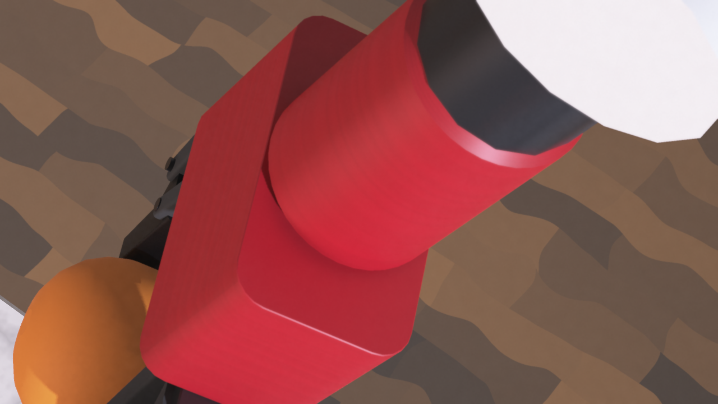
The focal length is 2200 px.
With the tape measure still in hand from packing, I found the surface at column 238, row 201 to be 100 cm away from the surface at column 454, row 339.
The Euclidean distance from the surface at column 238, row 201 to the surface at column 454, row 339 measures 100 cm.
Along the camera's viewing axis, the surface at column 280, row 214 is 41 cm out.
